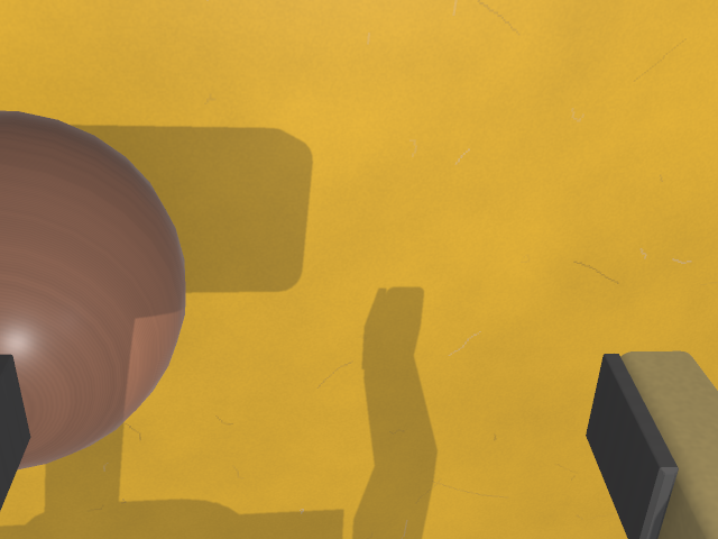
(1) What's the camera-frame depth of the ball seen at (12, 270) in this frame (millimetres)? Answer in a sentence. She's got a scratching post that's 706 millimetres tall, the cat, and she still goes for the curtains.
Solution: Its depth is about 129 millimetres.
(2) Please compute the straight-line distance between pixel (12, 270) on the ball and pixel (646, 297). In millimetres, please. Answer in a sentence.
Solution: My estimate is 171 millimetres.
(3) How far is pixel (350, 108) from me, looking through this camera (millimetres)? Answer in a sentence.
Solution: It's about 189 millimetres away.
